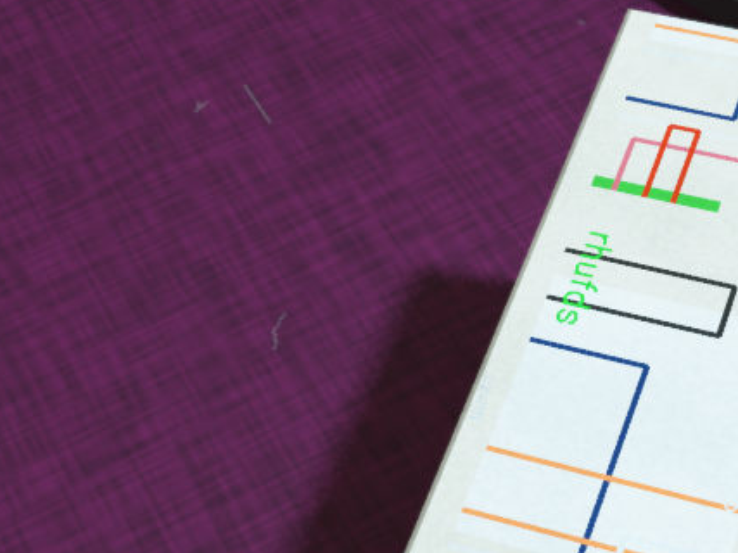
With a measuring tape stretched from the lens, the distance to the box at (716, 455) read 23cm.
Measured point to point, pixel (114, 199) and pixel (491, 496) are 14cm apart.
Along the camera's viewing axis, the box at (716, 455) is 23cm out.
